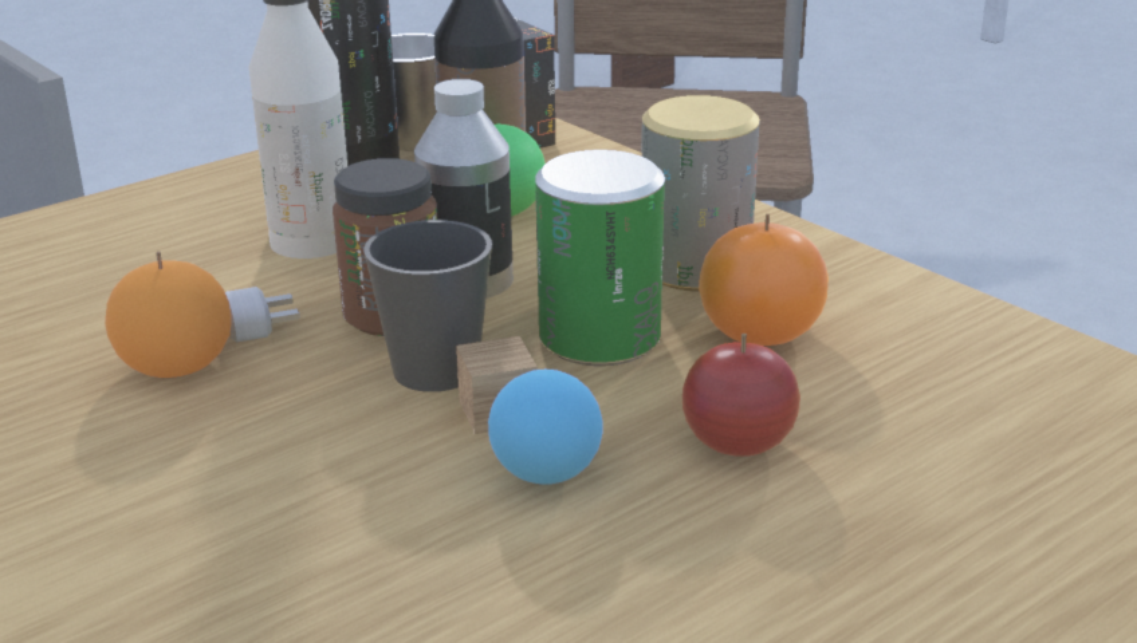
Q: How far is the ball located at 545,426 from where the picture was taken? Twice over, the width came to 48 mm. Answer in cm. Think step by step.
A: Real span = 4.8 cm, as given
Endpoints: (488, 427), (601, 427)
Span in pixels = 601 - 488 = 113 px
Focal length ≈ 1420 px
Distance from the camera = focal length × real span / span in pixels = 1420 × 4.8 / 113 = 60.3 cm
